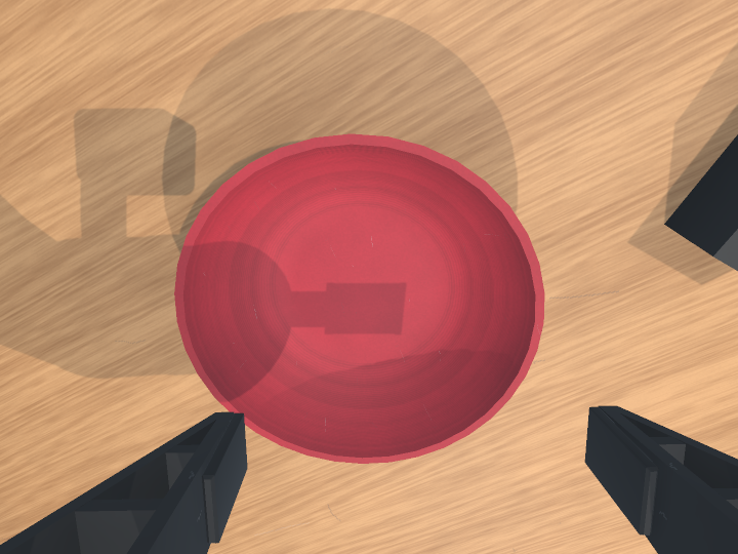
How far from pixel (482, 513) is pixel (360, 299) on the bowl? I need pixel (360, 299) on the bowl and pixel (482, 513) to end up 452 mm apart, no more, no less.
~130 mm.
